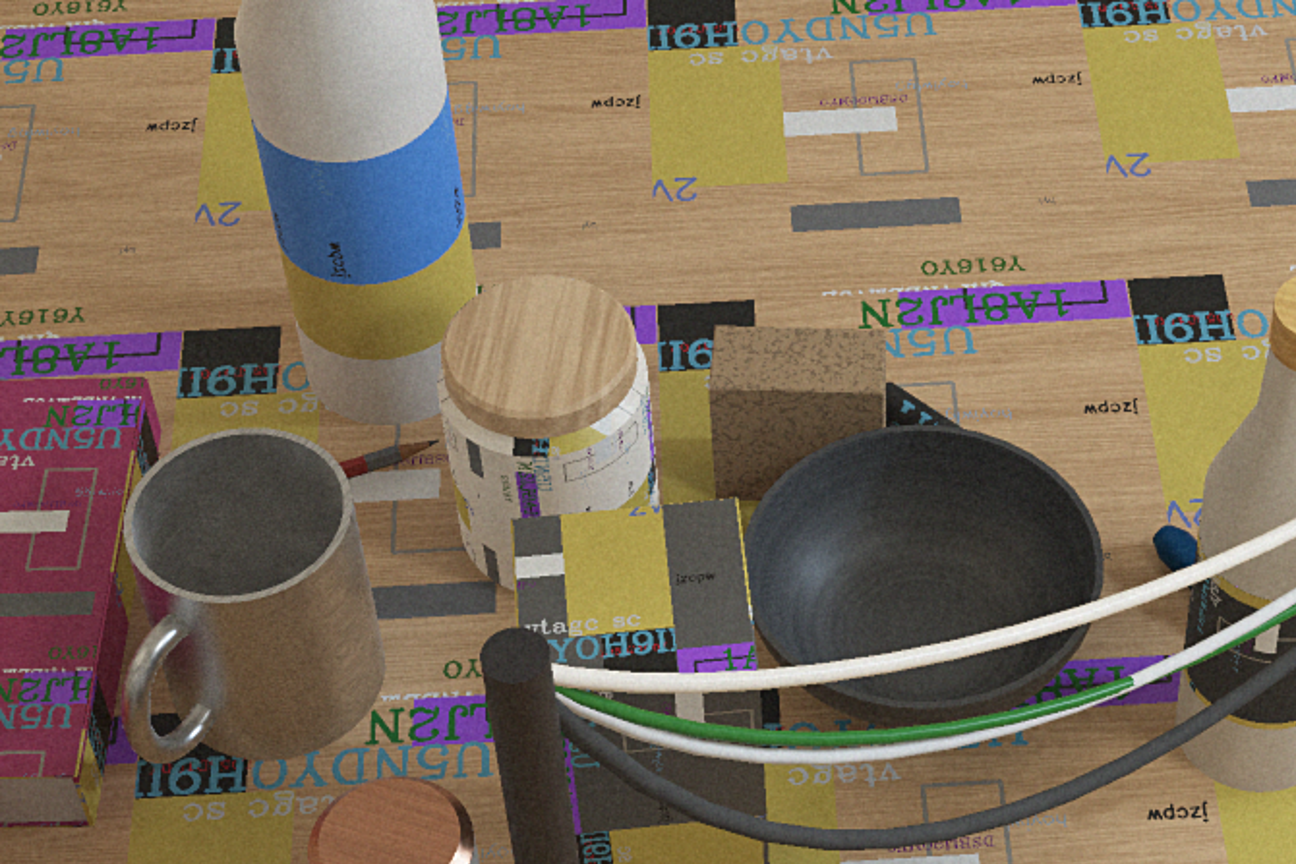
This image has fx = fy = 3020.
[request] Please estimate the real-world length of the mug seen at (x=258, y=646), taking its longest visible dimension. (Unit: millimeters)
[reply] The longest visible dimension of the mug seen at (x=258, y=646) is 125 millimetres.
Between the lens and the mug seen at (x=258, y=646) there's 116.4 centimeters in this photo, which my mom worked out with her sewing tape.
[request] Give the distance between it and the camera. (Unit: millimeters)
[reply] Measured from the camera, the mug seen at (x=258, y=646) is 1164 millimetres away.
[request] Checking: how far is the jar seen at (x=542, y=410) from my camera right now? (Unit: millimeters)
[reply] The distance from the camera to the jar seen at (x=542, y=410) is 1184 millimetres.
